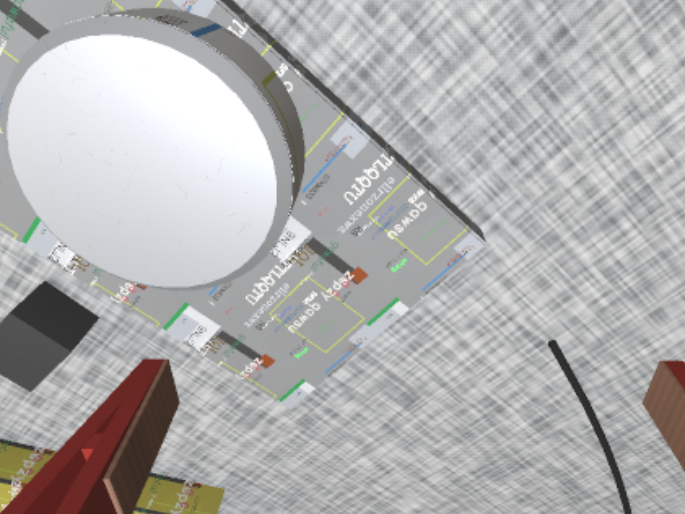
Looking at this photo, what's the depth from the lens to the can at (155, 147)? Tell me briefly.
Close to 14.9 cm.
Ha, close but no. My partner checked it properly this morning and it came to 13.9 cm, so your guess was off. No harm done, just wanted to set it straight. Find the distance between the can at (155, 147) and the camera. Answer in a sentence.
That's 13.9 cm.
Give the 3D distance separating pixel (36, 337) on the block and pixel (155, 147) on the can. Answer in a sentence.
It comes to 11.4 cm.
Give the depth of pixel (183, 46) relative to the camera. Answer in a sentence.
It's 12.7 cm away.
